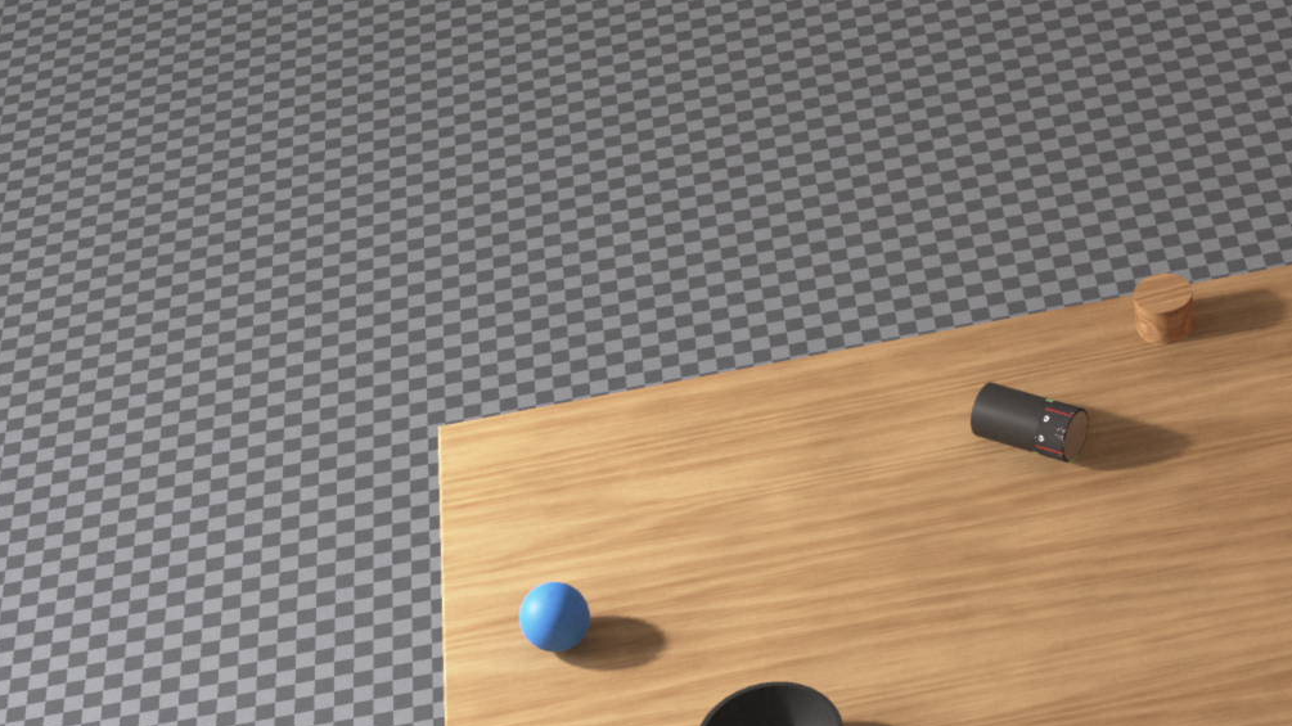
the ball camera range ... 164 centimetres.
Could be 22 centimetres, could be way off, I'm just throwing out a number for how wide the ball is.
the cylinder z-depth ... 175 centimetres.
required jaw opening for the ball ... 4 centimetres.
